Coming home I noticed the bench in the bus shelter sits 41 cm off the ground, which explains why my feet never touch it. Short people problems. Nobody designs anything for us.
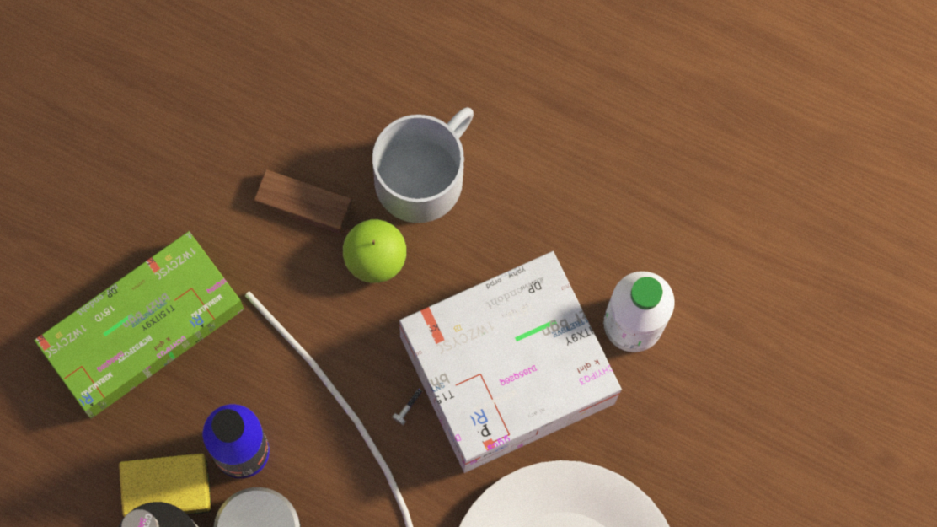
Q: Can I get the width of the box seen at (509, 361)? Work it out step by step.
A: Distance ≈ 200.6 cm
Edges: (429, 397), (588, 324)
Size in pixels = √((588 - 429)² + (397 - 324)²) = 175 px
Focal length ≈ 2050 px
Real size = distance · size in pixels / focal length = 200.6 · 175 / 2050 = 17.1 cm
